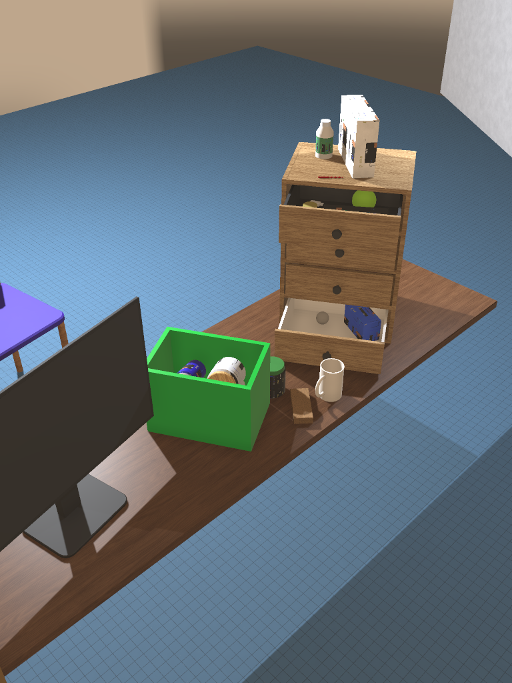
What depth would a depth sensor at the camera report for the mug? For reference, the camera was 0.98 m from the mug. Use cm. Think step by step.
Depth = 98.0 cm, as given
No estimate is needed, so the answer is 98.0 cm.
